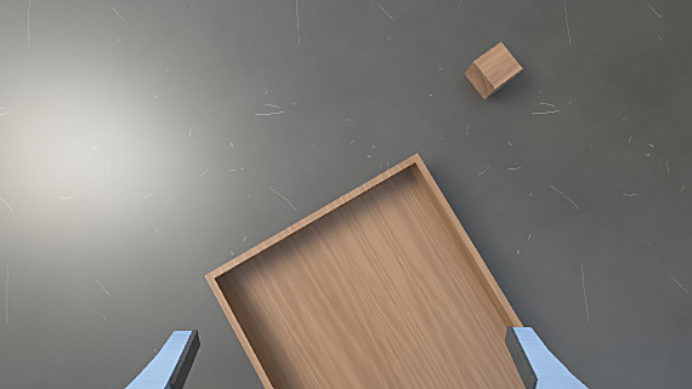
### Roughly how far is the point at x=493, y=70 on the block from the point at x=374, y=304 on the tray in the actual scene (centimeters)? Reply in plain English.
Around 16.1 centimetres.

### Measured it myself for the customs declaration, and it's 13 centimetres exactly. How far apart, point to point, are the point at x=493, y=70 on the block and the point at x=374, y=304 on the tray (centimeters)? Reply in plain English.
I'll go with the given 13 centimetres.

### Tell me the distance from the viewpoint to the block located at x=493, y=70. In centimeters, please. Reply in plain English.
The depth is 22.1 centimetres.

